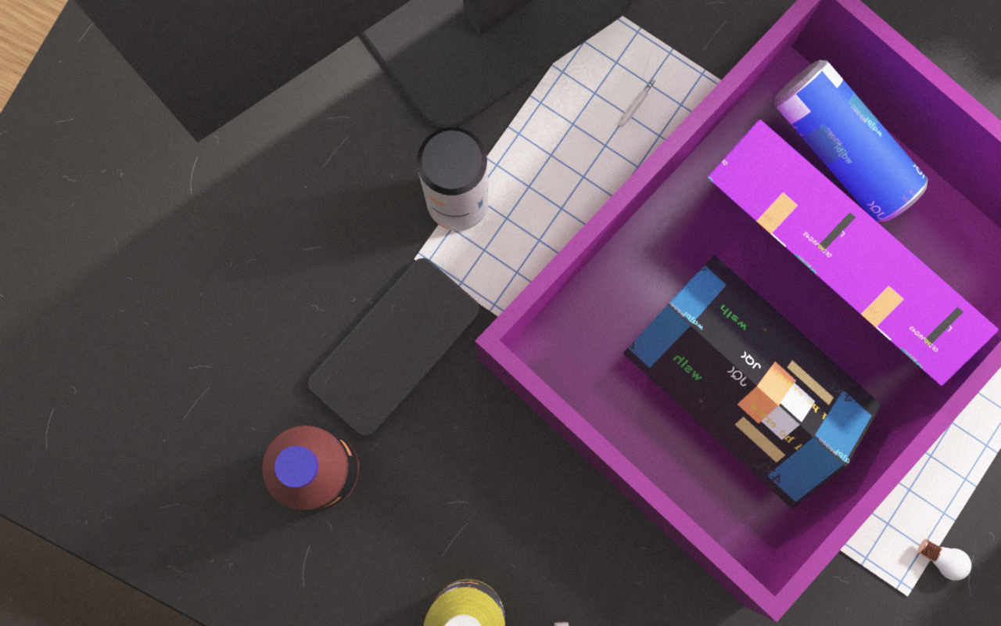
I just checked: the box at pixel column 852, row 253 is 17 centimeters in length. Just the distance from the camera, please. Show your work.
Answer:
Real size ≈ 17.0 cm (as stated)
Edge pixels: (733, 147), (970, 357)
Apparent size = √((970 − 733)² + (357 − 147)²) = 317 px
Focal length ≈ 1220 px
Depth = focal length × real size / apparent size = 1220 × 17.0 / 317 = 65.4 cm
